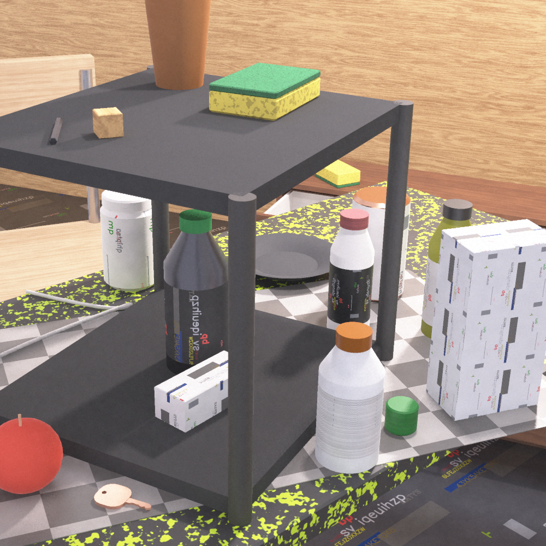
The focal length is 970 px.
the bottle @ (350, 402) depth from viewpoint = 79 centimetres
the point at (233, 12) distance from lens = 324.9 centimetres
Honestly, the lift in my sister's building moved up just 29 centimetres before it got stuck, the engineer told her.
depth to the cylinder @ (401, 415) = 86.2 centimetres
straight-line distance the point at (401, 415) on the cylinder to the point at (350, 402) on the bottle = 9.1 centimetres
